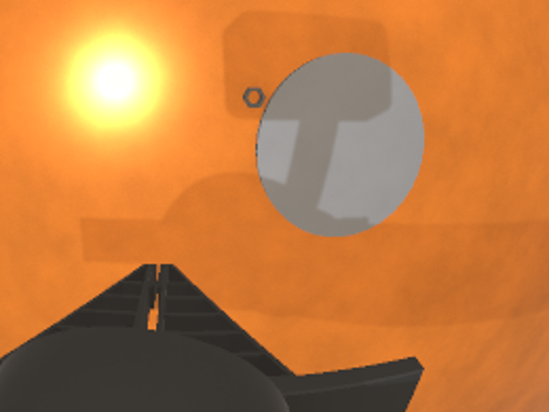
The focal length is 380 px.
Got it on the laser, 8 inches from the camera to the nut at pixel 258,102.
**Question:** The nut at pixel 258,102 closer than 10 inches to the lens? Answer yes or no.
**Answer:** Yes

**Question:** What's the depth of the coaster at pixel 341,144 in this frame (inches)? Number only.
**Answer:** 9

